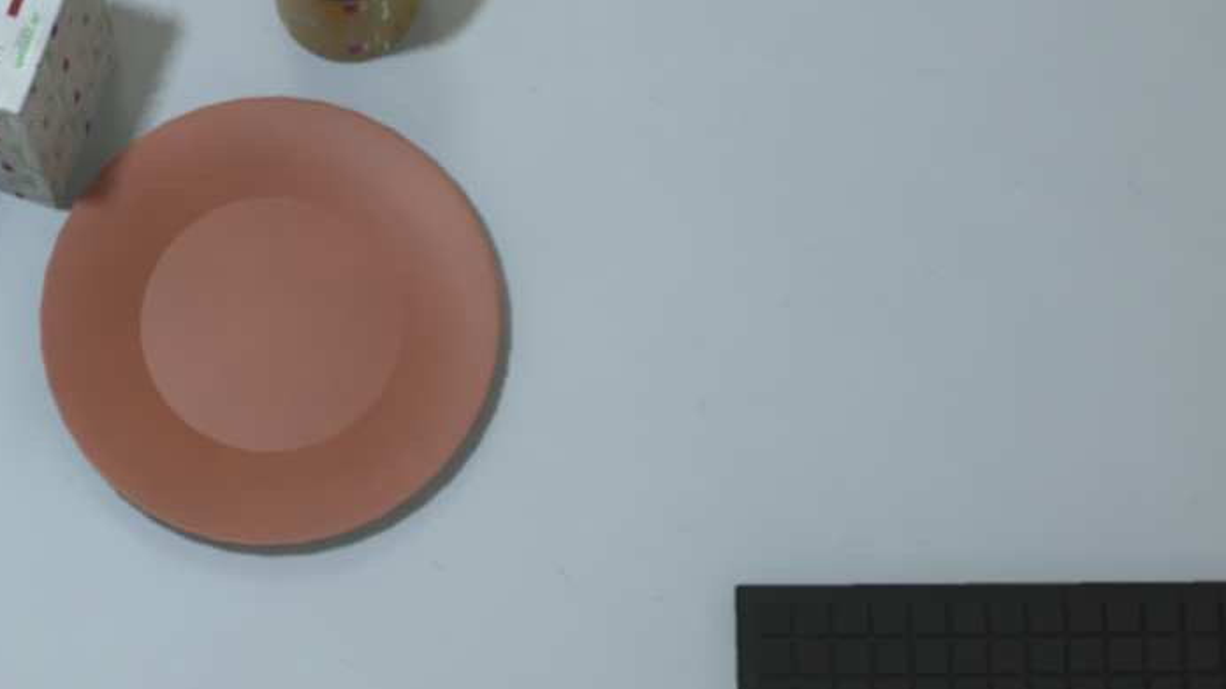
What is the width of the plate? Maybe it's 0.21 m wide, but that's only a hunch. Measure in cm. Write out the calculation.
Distance from the camera ~ 179.7 cm
Edges: (41, 320), (500, 320)
Span in pixels = 500 - 41 = 459 px
Focal length ~ 3630 px
Real span = distance from the camera * span in pixels / focal length = 179.7 * 459 / 3630 = 22.7 cm
